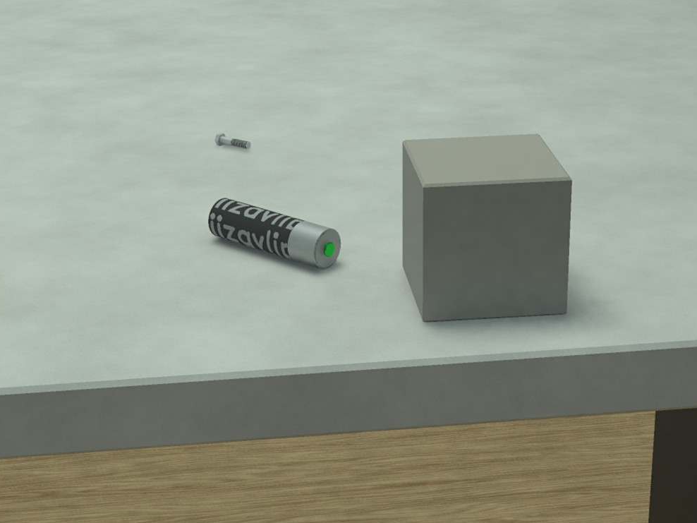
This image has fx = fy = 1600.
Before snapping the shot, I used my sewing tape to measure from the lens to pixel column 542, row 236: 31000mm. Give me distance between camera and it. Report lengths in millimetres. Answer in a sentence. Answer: That 31000mm doesn't fit this picture. I'd estimate 637mm.
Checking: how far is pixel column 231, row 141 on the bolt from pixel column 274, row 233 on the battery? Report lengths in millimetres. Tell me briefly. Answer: Roughly 167mm.
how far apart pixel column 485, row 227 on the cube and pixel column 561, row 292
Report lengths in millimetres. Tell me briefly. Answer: roughly 44mm
